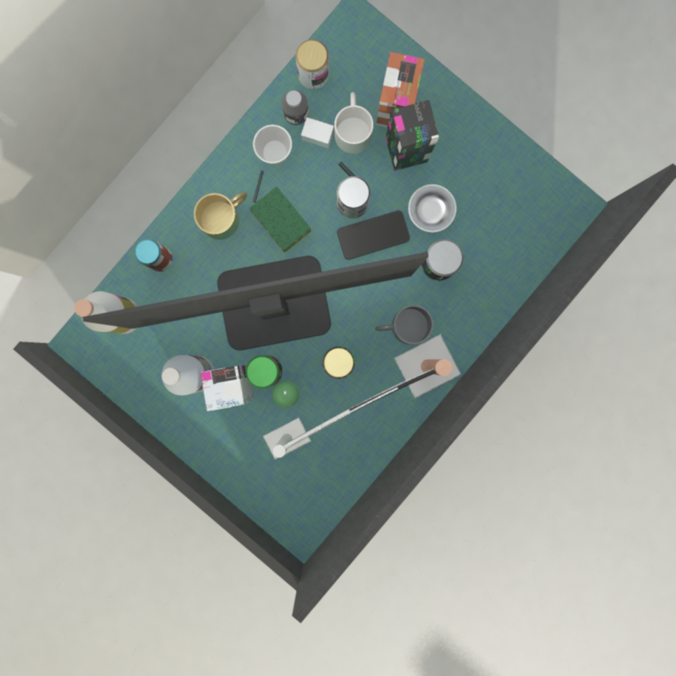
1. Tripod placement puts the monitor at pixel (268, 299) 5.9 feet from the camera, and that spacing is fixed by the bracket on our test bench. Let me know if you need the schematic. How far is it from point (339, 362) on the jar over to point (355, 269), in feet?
1.2 feet.
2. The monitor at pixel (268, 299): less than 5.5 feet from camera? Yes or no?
No.
